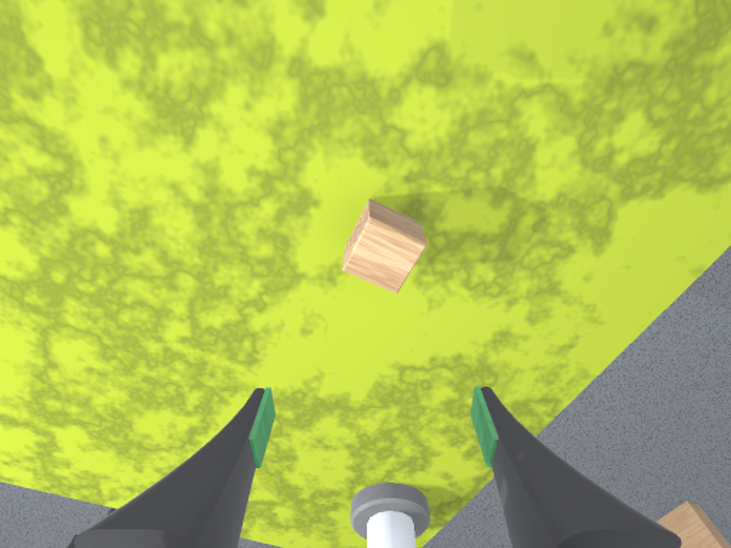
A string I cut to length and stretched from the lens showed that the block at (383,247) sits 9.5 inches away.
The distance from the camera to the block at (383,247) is 9.5 inches.
